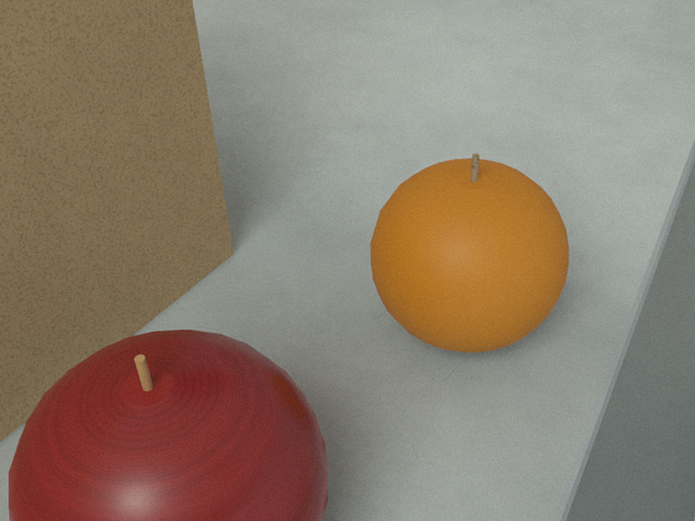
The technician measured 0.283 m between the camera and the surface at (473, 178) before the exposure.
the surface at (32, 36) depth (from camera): 0.243 m
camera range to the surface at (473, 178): 0.283 m
